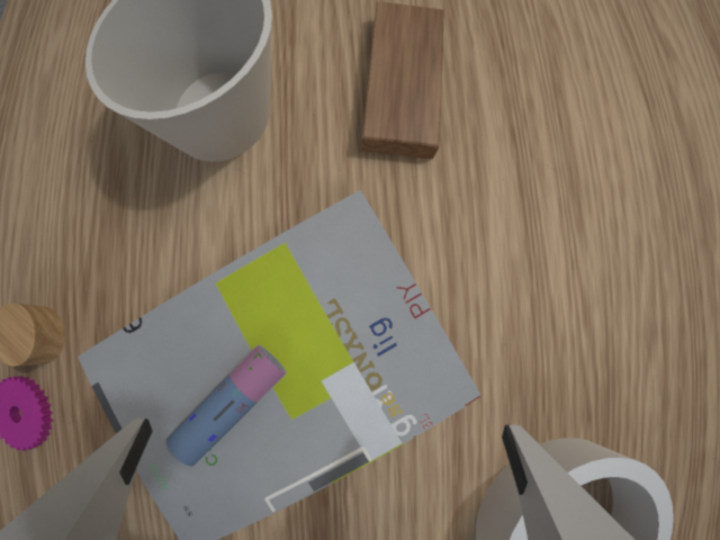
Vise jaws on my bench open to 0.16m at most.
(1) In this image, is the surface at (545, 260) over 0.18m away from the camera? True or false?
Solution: True.
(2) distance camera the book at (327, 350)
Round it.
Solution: 0.22m.
